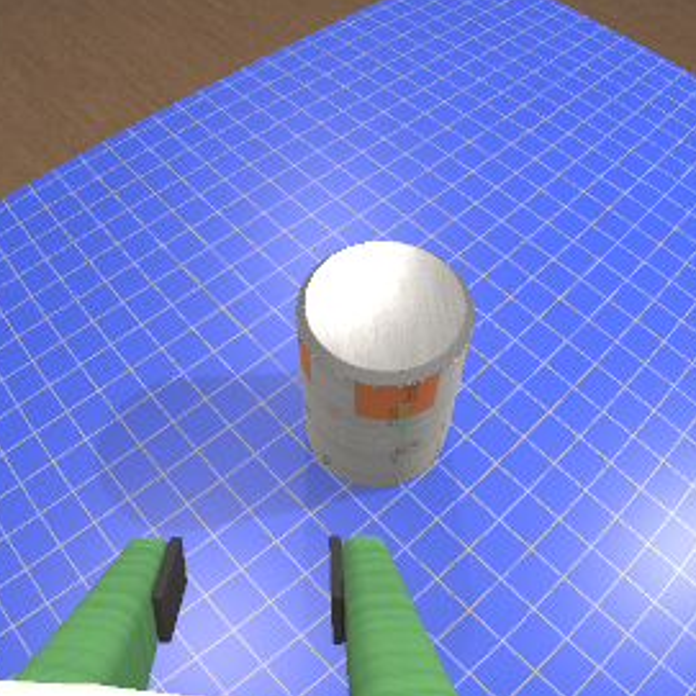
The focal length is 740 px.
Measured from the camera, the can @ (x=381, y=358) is 11.3 inches away.
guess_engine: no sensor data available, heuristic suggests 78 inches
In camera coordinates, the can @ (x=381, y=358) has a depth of 11.3 inches.
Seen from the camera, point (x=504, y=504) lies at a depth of 14.5 inches.
